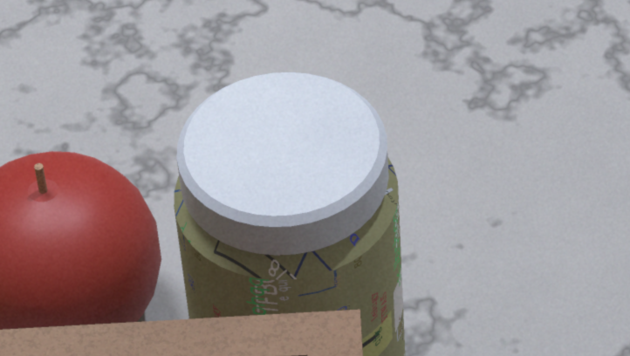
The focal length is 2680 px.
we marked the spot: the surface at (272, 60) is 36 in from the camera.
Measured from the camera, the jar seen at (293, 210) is 28 in away.
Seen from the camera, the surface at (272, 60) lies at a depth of 36 in.
